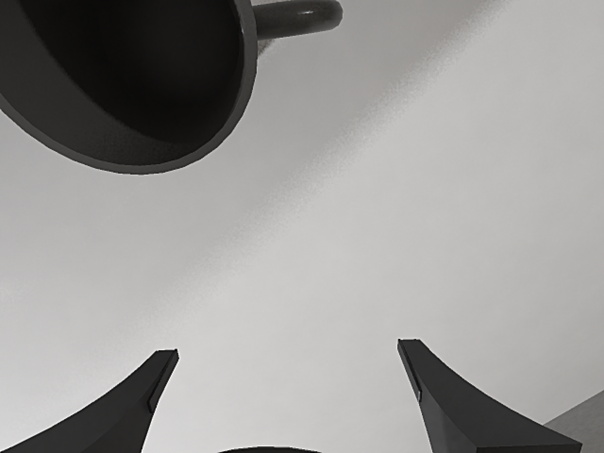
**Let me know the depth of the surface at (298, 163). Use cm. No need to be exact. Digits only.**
22

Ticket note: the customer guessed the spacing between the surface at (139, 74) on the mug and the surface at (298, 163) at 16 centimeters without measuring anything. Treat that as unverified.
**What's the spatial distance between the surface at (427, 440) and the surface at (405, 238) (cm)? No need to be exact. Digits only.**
33

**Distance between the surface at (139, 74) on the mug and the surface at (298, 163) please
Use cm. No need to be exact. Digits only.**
10

